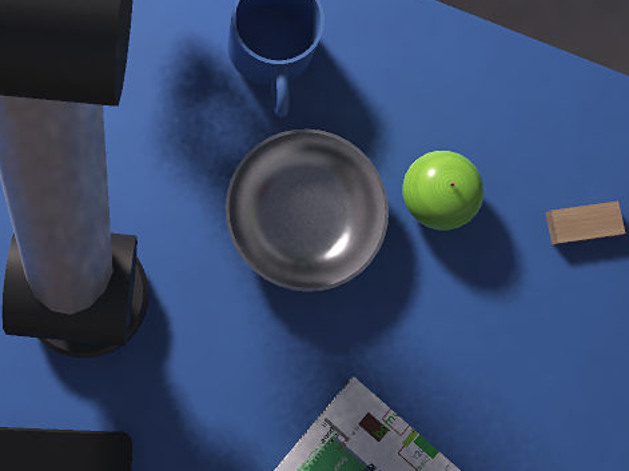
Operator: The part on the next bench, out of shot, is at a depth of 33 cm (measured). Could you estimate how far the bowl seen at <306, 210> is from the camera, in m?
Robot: About 0.969 m
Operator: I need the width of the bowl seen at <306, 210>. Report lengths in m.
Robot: About 0.134 m
